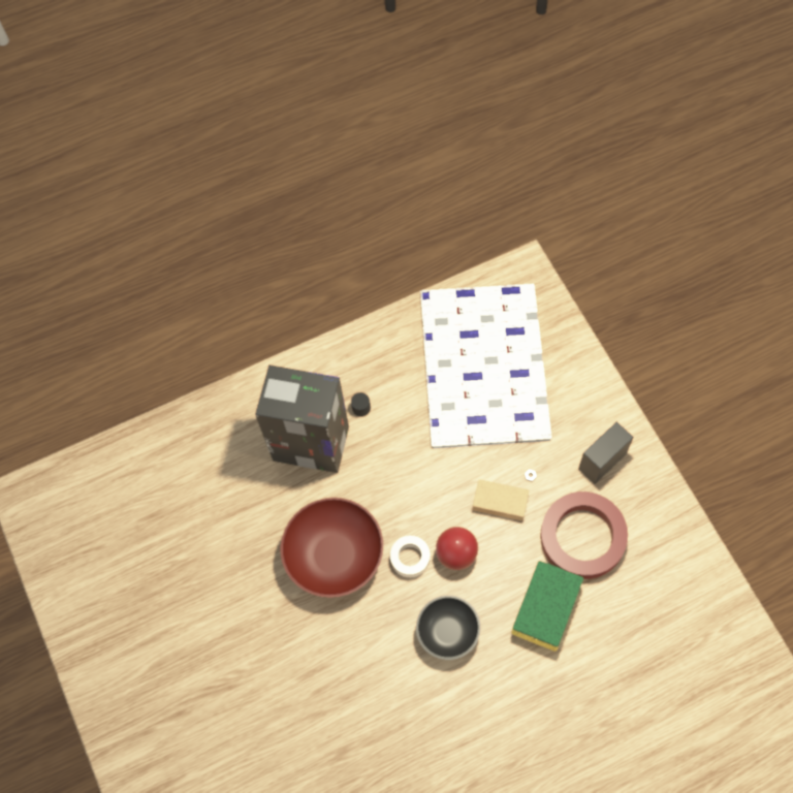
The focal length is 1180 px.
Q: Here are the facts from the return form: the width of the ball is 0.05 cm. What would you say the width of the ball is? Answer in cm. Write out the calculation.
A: 0.05 cm can't be right, so I'll go by the picture.
Distance from the camera ≈ 153.0 cm
Edge pixels: (436, 548), (478, 548)
Size in the image = 478 - 436 = 42 px
Real size = distance from the camera * size in the image / focal length = 153.0 * 42 / 1180 = 5.4 cm
